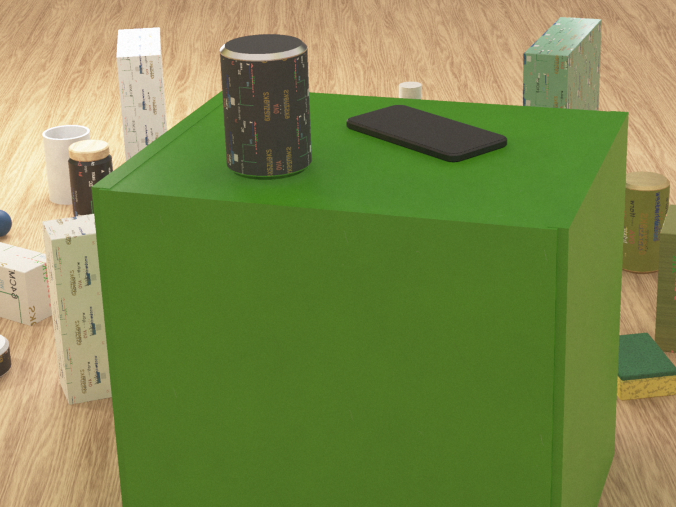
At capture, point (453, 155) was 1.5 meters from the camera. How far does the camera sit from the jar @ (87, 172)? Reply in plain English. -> It's 2.49 meters away.
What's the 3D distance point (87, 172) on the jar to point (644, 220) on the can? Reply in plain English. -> Straight line: 0.88 meters.
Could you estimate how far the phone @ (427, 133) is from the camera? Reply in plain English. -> The depth is 1.56 meters.
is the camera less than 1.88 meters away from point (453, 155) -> Yes
